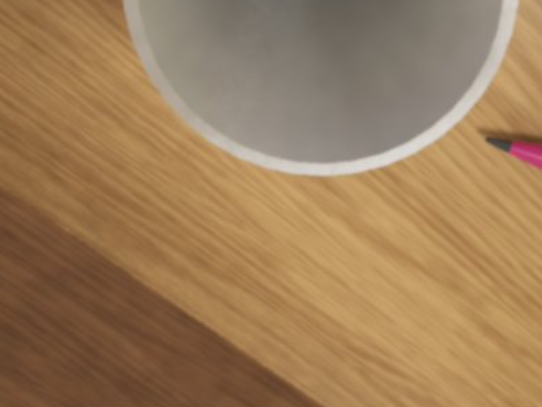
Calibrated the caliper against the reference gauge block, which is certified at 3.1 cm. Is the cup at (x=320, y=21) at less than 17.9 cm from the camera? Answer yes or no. no
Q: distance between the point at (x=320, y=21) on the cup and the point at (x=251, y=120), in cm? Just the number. 6
